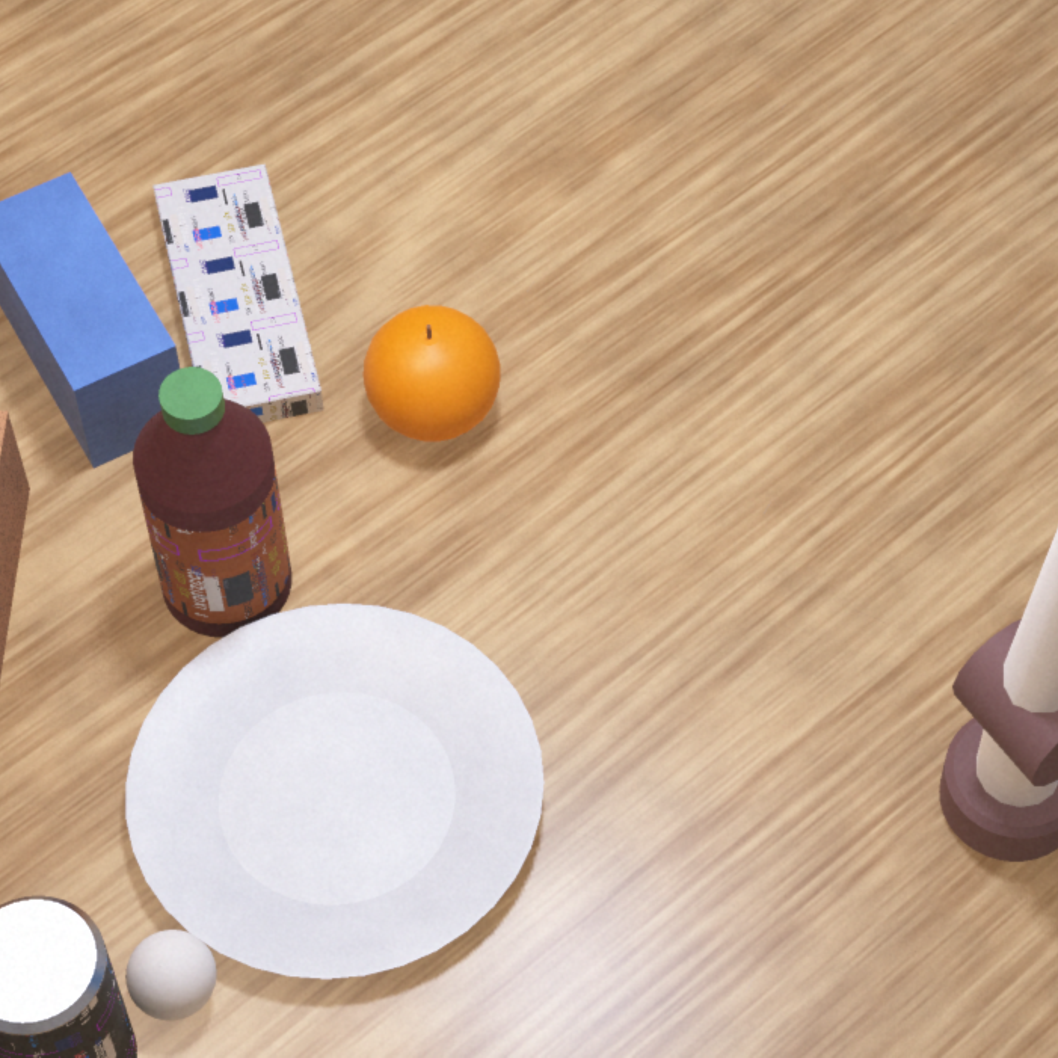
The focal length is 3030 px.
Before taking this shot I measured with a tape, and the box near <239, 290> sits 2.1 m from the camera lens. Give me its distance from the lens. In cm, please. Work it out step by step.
Distance from the camera ≈ 210.0 cm (from the question)
So the depth is 210.0 cm.
